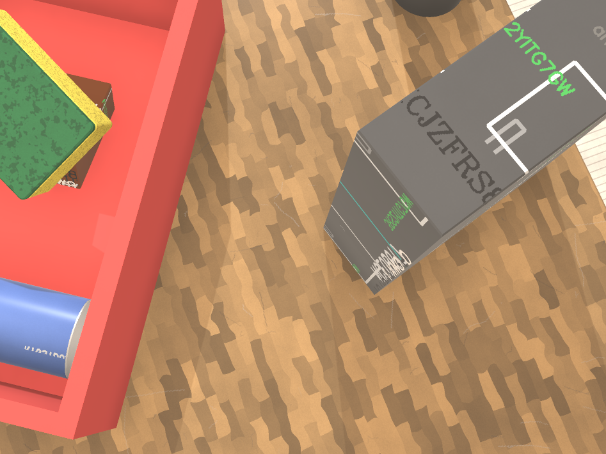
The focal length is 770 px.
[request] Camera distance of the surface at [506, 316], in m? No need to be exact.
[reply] Around 0.55 m
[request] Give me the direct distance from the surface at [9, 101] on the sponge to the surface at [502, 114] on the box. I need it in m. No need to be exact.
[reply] Around 0.29 m
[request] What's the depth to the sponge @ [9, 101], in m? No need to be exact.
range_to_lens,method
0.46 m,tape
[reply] 0.46 m
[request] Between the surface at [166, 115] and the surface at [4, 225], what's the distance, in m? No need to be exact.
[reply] Around 0.18 m
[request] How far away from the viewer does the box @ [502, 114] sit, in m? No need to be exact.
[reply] Around 0.35 m
